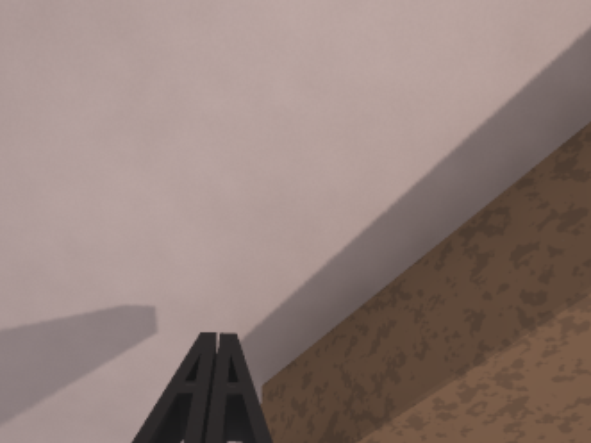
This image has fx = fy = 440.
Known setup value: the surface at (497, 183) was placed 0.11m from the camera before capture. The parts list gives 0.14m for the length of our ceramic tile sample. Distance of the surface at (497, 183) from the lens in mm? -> 110 mm
